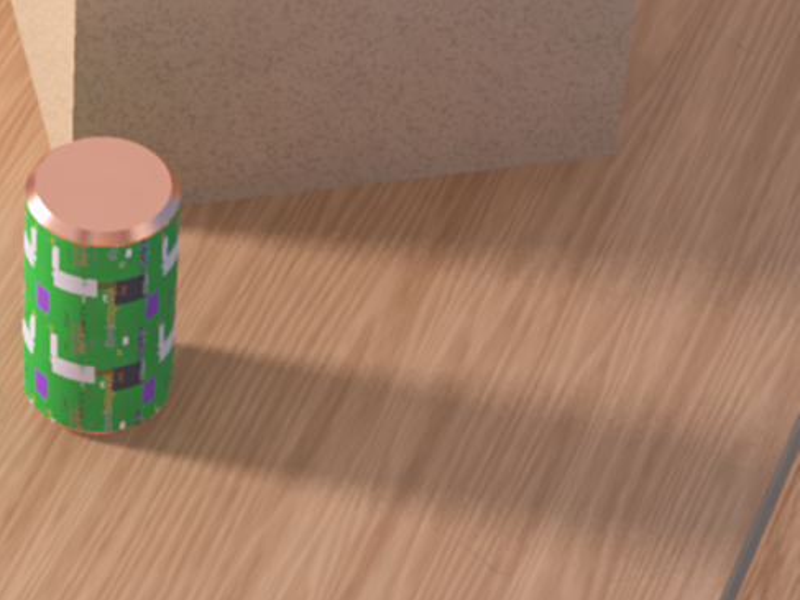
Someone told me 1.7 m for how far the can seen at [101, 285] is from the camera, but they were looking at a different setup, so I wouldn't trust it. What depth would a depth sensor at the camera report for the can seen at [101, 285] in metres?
1.84 metres

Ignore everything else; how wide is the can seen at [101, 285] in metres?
0.06 metres

